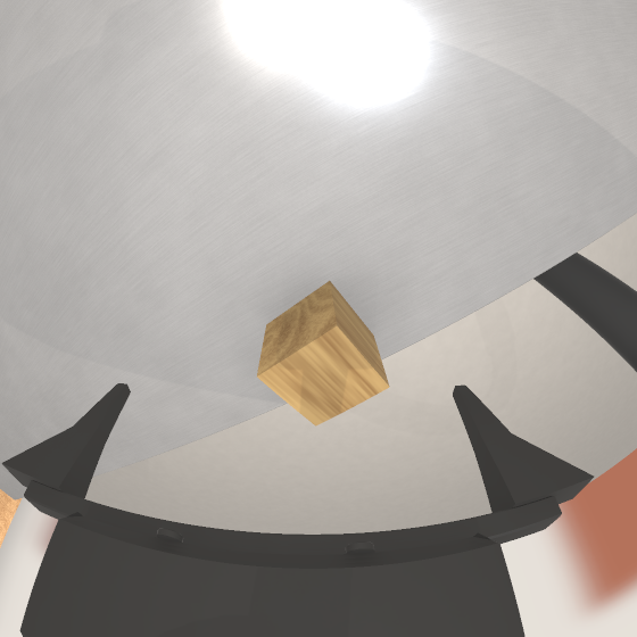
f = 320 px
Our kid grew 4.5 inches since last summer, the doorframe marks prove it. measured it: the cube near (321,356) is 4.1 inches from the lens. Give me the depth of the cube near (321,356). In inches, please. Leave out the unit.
4.1
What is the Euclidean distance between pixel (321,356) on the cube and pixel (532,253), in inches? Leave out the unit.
4.3
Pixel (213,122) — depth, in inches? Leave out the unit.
3.7
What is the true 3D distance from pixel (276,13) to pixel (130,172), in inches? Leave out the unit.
3.2
